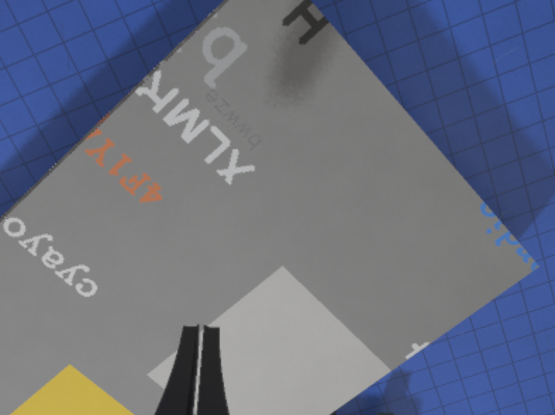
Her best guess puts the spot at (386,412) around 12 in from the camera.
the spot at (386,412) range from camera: 9 in
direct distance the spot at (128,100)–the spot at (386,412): 6 in
